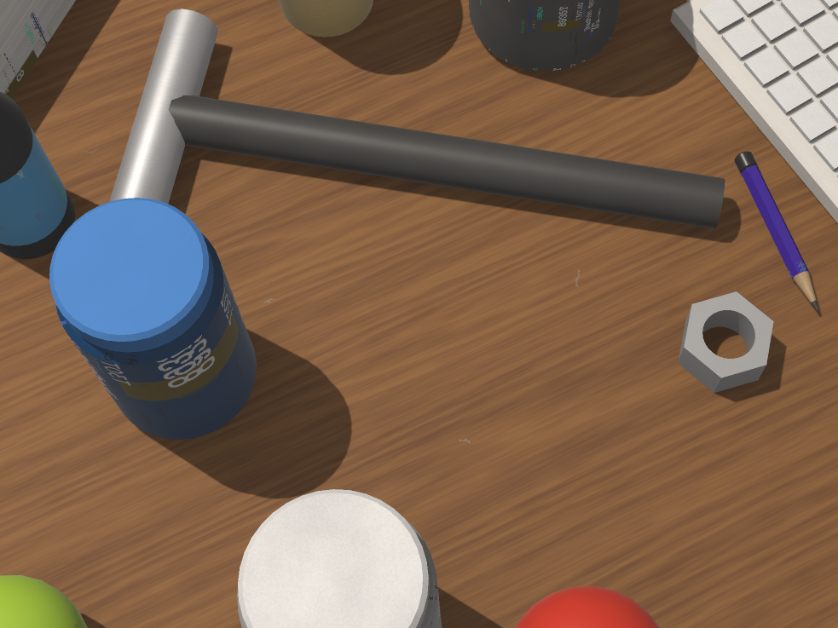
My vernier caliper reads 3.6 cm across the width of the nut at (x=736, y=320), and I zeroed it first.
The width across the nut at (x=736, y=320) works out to 3.6 cm.
